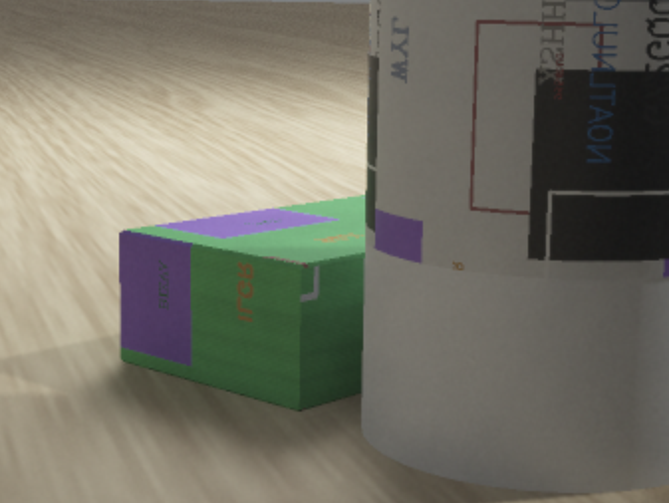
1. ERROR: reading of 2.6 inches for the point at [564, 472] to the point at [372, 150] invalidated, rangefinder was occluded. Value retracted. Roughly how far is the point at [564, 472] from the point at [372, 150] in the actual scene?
About 2.8 inches.
